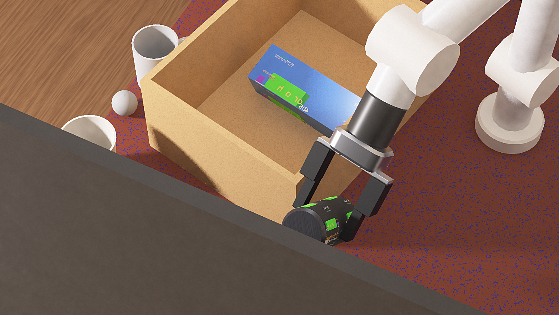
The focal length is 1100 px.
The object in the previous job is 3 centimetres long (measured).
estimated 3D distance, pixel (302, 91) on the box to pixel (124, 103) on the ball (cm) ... 29.3
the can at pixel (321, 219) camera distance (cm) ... 144.2
